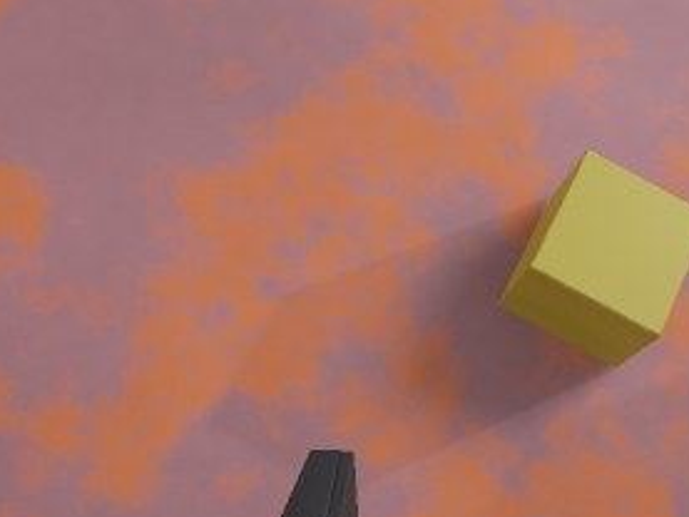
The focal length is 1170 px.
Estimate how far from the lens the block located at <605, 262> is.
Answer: 31.5 cm
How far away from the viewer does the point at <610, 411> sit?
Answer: 34.5 cm
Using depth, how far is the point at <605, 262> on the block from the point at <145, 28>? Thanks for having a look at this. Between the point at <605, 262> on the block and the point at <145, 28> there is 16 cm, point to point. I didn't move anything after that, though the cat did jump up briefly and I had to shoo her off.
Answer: 16 cm
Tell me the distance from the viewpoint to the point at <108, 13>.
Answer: 36.9 cm
